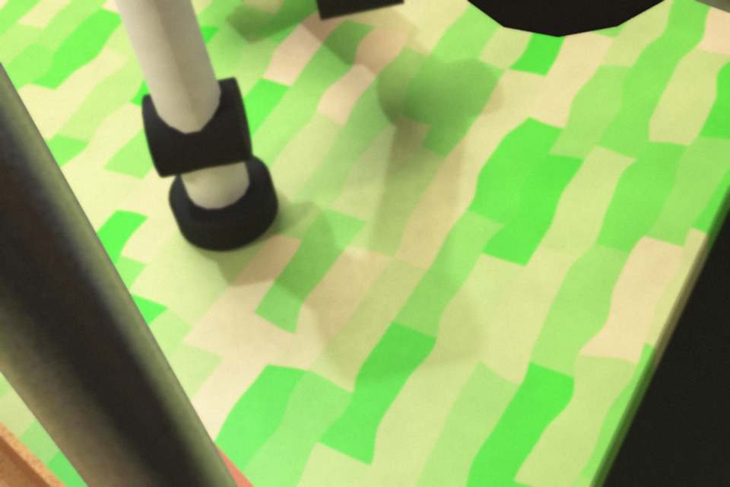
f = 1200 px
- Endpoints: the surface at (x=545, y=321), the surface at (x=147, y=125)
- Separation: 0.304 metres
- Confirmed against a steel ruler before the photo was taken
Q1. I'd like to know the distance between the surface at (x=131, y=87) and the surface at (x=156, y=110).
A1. It comes to 0.221 metres.

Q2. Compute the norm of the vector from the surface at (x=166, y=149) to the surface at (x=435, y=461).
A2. I get 0.279 metres.

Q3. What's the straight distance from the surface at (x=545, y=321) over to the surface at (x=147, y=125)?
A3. The stated value is 0.304 metres.

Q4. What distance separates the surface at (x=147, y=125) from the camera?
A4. 0.824 metres from the camera.

